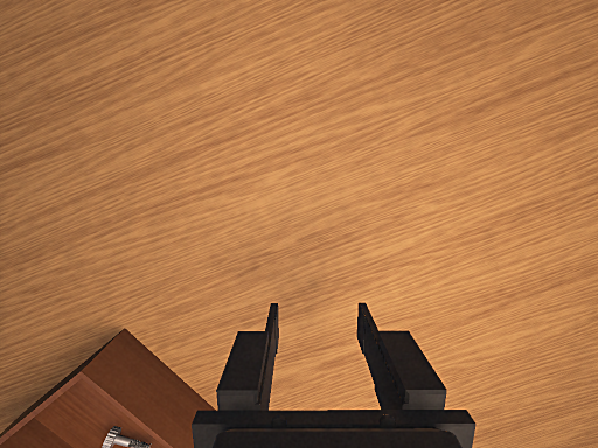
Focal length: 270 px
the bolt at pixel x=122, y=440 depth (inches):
8.4
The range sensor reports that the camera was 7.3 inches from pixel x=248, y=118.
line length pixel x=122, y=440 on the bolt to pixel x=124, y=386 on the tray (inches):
3.4
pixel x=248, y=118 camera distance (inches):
7.3
